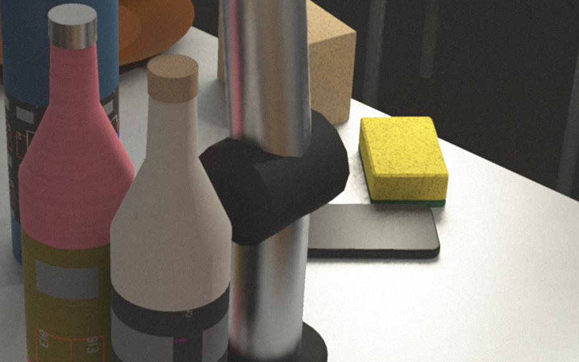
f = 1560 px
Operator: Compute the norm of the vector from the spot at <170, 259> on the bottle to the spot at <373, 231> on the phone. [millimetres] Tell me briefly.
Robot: roughly 388 millimeters
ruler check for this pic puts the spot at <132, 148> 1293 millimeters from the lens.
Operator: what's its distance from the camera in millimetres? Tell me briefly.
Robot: Depth: 1293 millimeters.
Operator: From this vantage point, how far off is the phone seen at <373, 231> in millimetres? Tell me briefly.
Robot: That's 1192 millimeters.
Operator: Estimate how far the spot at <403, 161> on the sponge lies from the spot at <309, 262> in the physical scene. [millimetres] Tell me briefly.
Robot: 130 millimeters
